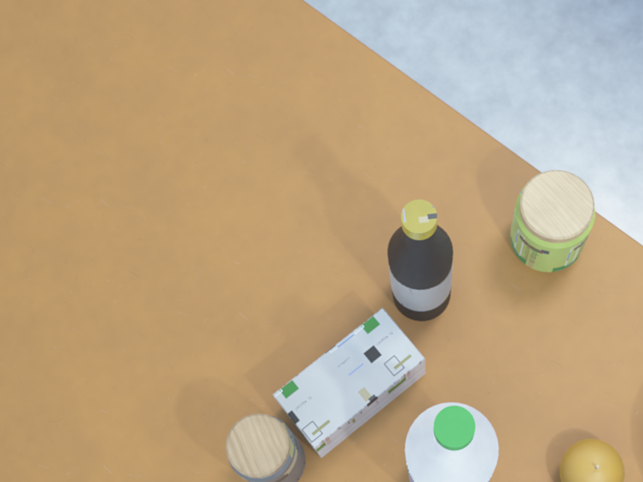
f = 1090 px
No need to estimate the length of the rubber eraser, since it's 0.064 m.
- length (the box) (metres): 0.132
